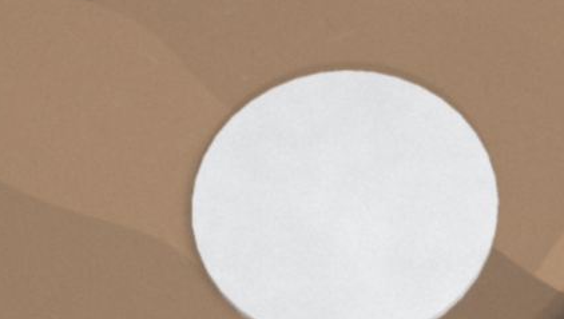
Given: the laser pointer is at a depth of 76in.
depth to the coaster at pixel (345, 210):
19.2in.
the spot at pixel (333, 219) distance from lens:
19.2in.
